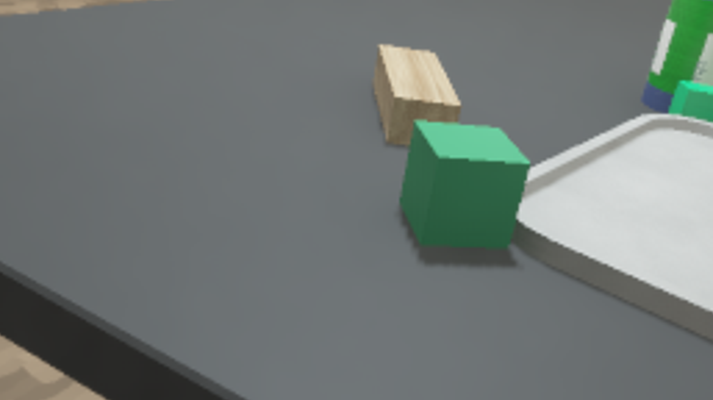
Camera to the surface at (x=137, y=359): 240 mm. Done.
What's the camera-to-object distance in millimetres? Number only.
240
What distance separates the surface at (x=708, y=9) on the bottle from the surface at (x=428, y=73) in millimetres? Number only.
207
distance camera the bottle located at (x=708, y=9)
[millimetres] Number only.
518
